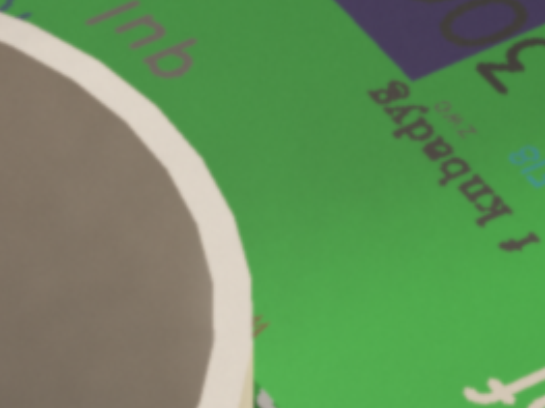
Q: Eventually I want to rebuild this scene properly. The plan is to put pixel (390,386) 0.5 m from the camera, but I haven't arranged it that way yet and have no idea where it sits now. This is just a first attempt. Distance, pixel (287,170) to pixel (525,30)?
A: I'd say 0.029 m.
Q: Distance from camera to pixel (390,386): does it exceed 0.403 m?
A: Yes.
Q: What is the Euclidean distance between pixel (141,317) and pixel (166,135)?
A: 0.021 m or so.
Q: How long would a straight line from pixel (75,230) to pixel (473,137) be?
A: About 0.046 m.
